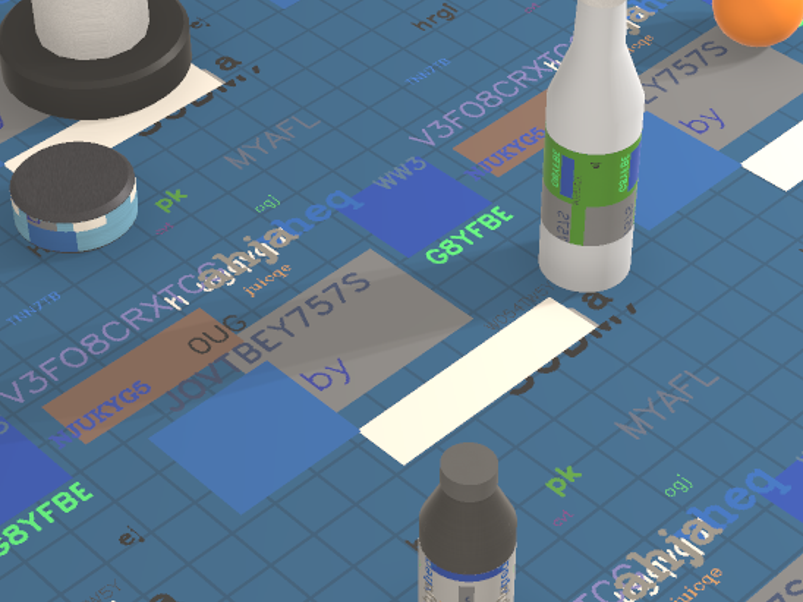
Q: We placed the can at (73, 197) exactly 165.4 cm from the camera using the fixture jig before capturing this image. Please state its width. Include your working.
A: Distance from the camera = 165.4 cm, as given
Edges: (10, 197), (137, 197)
Apparent size = 137 - 10 = 127 px
Focal length ≈ 2210 px
Physical size = distance from the camera · apparent size / focal length = 165.4 · 127 / 2210 = 9.5 cm
